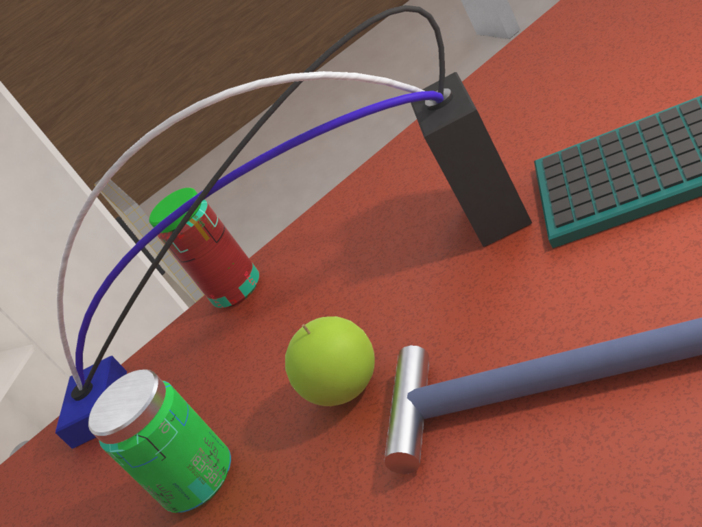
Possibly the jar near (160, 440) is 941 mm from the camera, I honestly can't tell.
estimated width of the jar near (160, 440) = 72 mm
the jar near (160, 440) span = 127 mm
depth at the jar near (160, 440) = 702 mm
